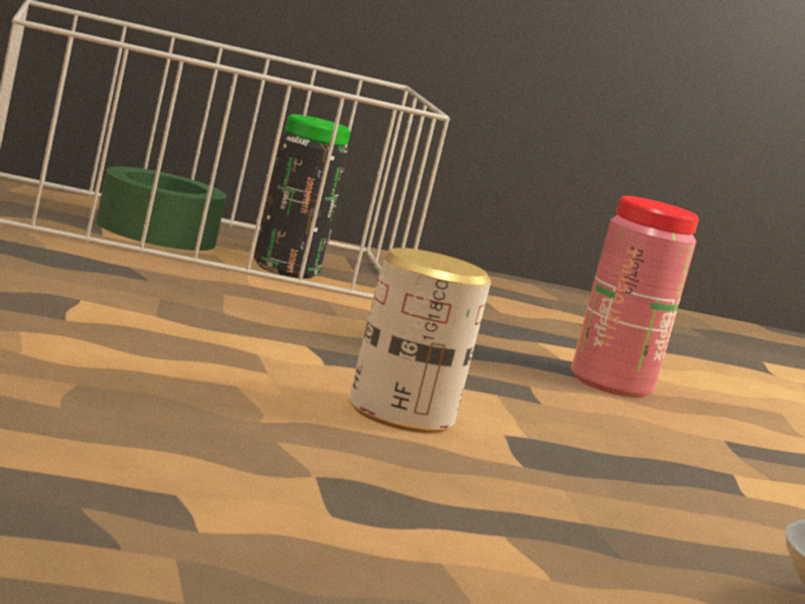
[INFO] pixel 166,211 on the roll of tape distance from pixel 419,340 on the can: 47.6 cm
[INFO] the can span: 12.2 cm
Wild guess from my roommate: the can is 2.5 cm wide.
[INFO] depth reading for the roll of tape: 157.4 cm
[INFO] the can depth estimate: 116.5 cm
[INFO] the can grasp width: 7.3 cm
